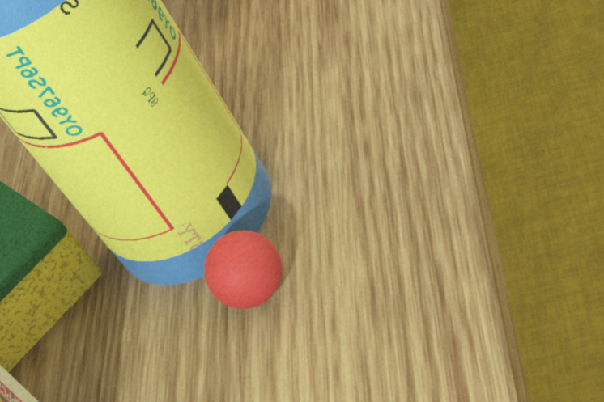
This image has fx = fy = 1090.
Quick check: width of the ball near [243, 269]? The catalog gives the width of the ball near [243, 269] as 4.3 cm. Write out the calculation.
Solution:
Physical span ~ 4.3 cm (from the question)
There's nothing to calculate: the width is 4.3 cm.
